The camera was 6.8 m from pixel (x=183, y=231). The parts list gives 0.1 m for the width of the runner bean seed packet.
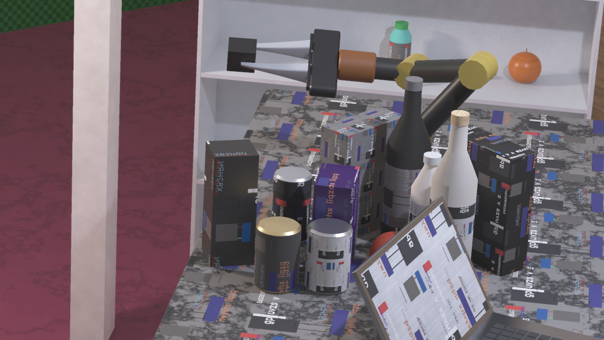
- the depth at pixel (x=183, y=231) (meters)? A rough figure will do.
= 6.8
